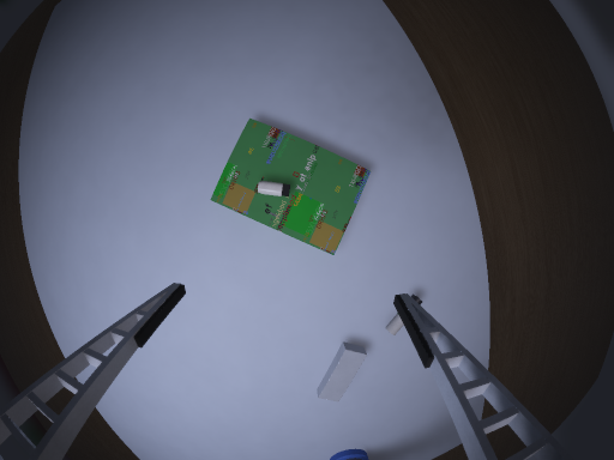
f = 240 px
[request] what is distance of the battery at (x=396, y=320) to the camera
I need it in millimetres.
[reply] 338 mm
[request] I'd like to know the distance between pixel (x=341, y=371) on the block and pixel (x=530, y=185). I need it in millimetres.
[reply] 1549 mm
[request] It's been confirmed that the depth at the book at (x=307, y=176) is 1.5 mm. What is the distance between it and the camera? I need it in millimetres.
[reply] Roughly 314 mm. The 1.5 mm figure must have the wrong number or unit.
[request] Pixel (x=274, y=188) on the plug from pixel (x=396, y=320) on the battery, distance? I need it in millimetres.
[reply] 268 mm
